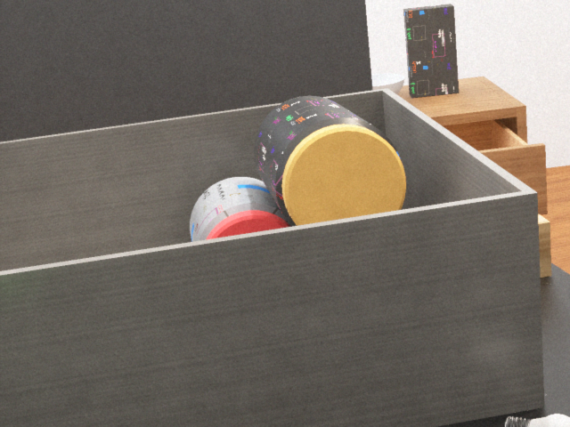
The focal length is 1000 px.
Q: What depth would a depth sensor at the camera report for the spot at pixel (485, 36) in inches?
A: 143.9
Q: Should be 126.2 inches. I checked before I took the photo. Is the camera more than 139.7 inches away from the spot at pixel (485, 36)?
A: no
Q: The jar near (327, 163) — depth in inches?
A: 20.2
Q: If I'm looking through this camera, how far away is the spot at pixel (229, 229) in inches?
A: 22.7
